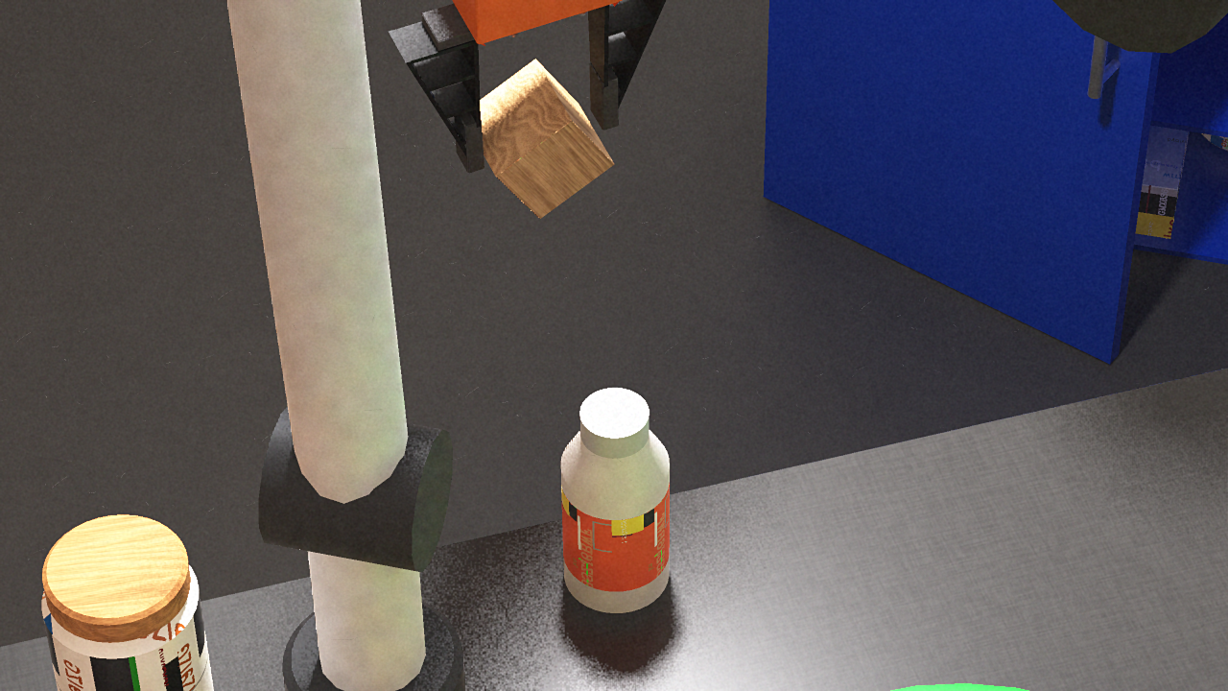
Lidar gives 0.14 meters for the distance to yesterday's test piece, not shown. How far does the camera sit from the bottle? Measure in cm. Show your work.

Actual size ≈ 4.7 cm
Opposite edges: (561, 500), (669, 500)
Apparent size = 669 - 561 = 108 px
Focal length ≈ 3390 px
Distance = focal length · actual size / apparent size = 3390 · 4.7 / 108 = 147.5 cm
